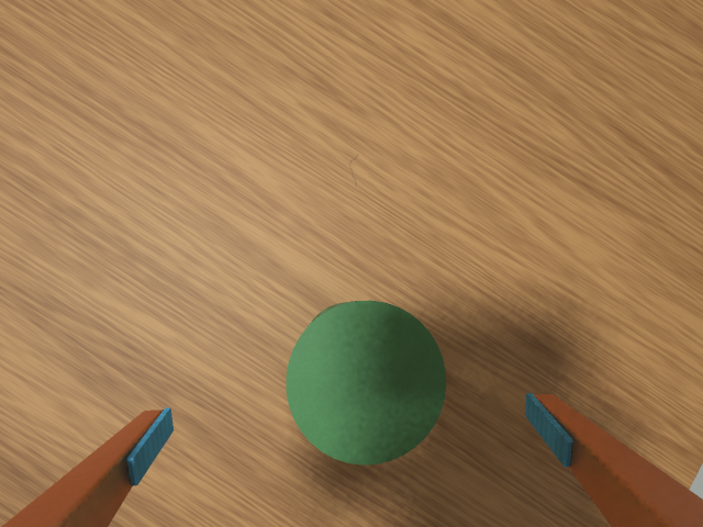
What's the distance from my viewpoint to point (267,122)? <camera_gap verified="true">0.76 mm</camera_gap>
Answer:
Roughly 183 mm. The 0.76 mm figure must have the wrong number or unit.
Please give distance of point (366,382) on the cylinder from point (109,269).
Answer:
127 mm
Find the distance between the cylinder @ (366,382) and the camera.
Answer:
104 mm
